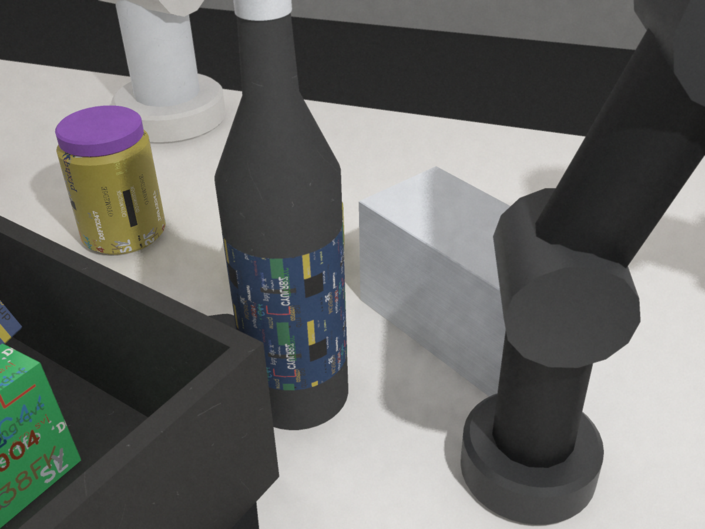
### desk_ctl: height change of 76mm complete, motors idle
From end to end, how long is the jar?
134mm

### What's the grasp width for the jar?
78mm

